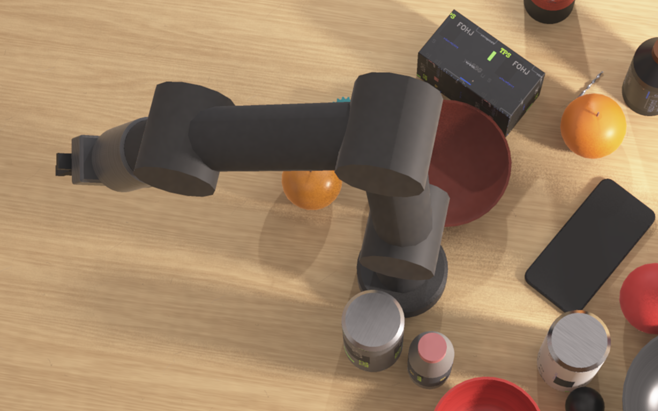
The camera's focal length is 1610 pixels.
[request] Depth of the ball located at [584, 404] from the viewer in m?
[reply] 1.73 metres
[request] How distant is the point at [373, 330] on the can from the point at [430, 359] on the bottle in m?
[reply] 0.07 metres
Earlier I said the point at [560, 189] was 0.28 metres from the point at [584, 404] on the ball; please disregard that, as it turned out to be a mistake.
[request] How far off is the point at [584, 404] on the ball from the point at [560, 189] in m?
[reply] 0.26 metres
